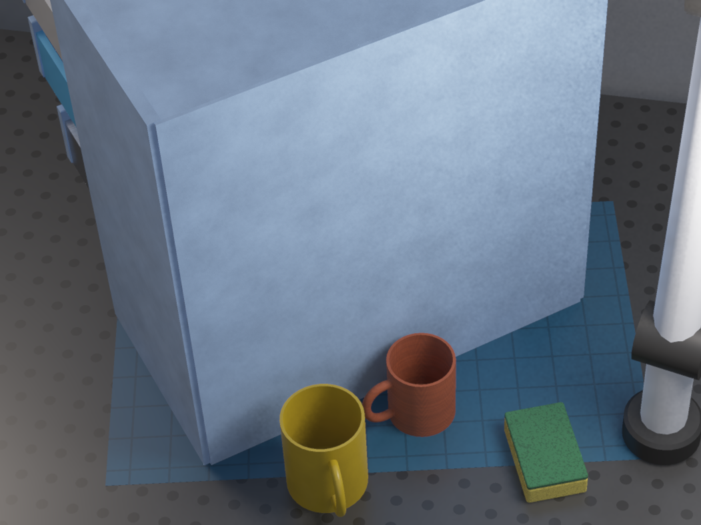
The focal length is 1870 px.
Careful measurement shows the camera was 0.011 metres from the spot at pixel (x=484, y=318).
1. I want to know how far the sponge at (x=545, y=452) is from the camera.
1.98 metres from the camera.
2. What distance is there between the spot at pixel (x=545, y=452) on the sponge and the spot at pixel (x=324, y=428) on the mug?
Around 0.24 metres.
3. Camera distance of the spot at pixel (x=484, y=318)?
That 0.011 metres doesn't fit this picture. I'd estimate 2.09 metres.
